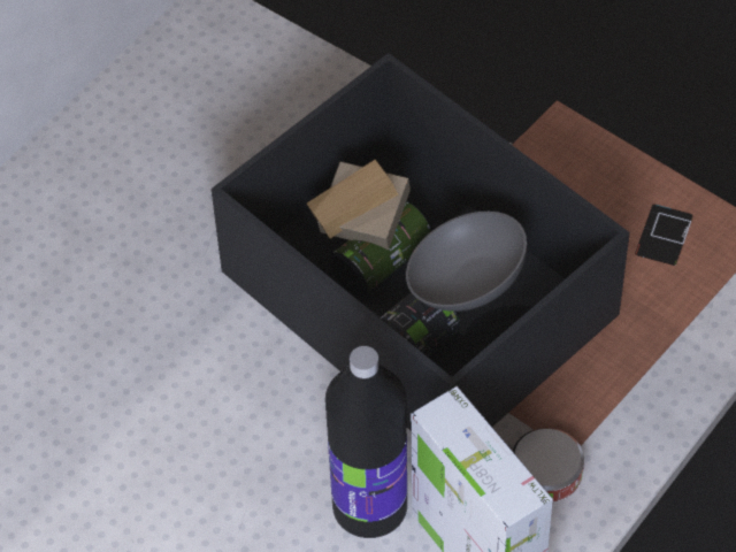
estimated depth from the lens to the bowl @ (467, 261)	8.8 feet
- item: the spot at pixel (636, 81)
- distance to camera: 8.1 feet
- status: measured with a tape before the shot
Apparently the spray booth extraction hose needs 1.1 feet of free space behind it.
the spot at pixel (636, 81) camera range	8.1 feet
